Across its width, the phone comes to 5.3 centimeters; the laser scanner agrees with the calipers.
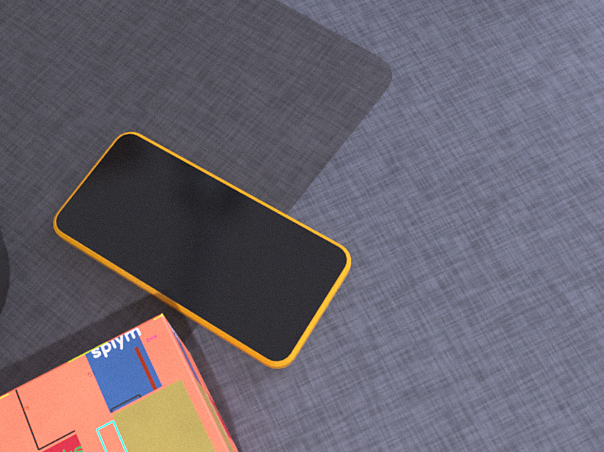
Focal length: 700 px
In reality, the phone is 5.3 centimeters wide.
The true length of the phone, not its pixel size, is 11 centimeters.
